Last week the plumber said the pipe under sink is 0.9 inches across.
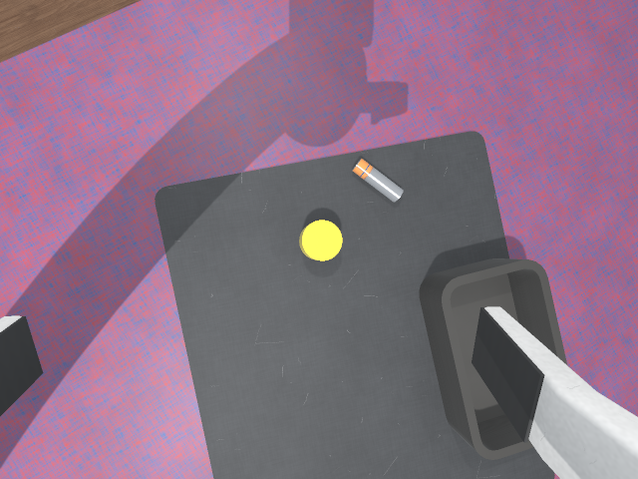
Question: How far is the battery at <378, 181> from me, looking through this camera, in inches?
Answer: Roughly 13 inches.

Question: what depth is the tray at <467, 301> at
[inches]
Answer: That's 14 inches.

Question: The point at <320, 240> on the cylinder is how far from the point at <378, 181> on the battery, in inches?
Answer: 3 inches

